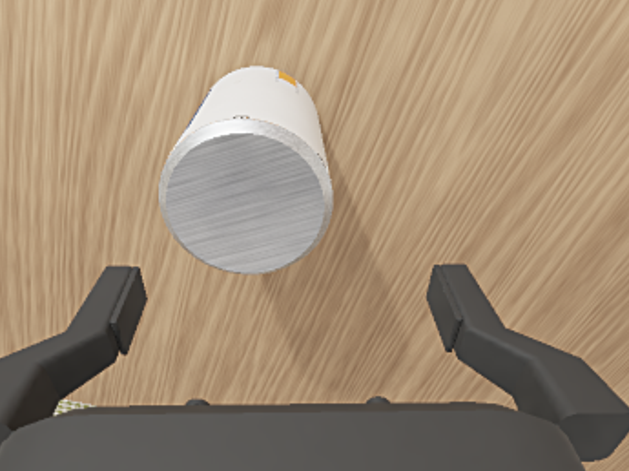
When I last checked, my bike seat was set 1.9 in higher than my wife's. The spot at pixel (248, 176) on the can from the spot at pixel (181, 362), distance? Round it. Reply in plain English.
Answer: About 10 in, straight-line.
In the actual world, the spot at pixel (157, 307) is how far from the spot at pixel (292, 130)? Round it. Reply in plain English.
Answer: That's roughly 9 in.
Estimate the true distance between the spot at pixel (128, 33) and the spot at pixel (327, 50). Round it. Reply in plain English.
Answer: Somewhere around 4 in.
